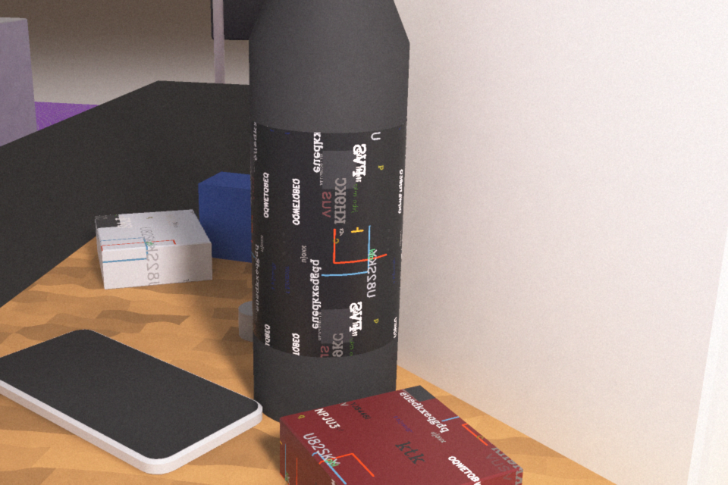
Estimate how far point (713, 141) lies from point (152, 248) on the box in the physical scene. Around 395 millimetres, point to point.
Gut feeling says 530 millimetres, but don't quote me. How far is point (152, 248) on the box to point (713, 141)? Around 395 millimetres, point to point.
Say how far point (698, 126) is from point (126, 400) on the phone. Roughly 299 millimetres.
